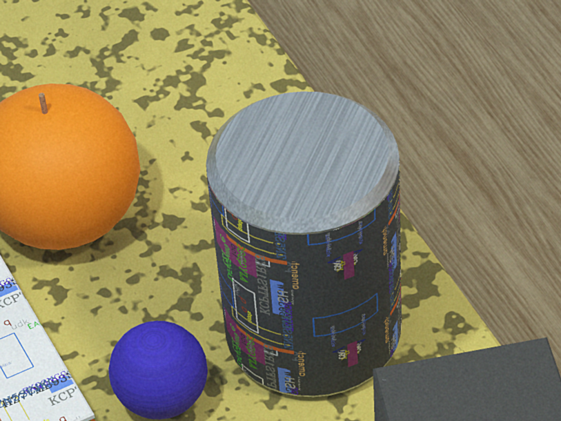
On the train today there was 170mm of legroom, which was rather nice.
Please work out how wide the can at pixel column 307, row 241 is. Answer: approximately 72mm
